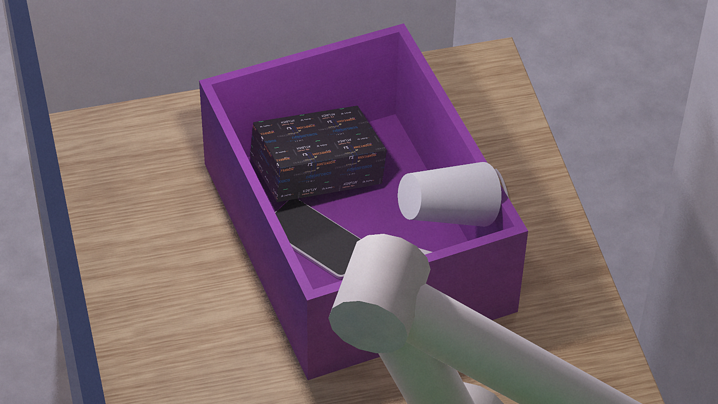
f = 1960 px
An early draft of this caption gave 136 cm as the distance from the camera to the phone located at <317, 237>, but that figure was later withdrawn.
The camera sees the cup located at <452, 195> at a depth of 248 cm.
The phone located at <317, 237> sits 267 cm from the camera.
